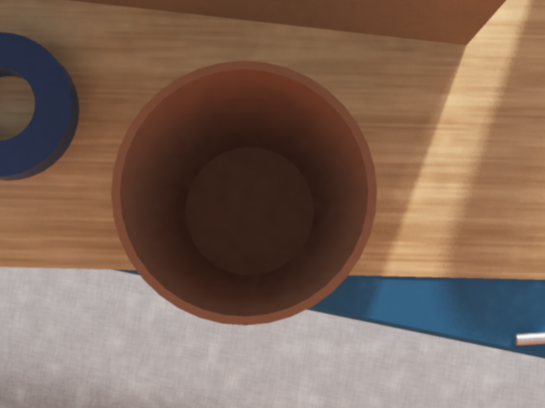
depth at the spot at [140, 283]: 117.1 centimeters.
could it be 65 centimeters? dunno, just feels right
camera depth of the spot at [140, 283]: 117.1 centimeters.
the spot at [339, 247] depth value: 37.8 centimeters.
